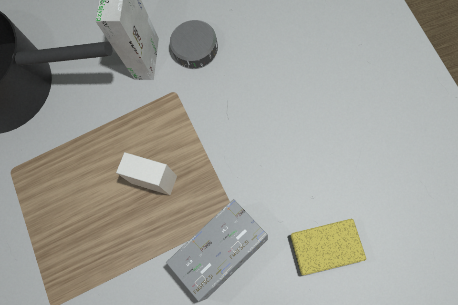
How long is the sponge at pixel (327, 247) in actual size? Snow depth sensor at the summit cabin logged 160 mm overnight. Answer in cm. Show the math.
Distance from the camera ≈ 58.6 cm
Edges: (295, 254), (360, 239)
Span in pixels = √((360 − 295)² + (254 − 239)²) = 67 px
Focal length ≈ 400 px
Physical span = distance from the camera × span in pixels / focal length = 58.6 × 67 / 400 = 9.8 cm
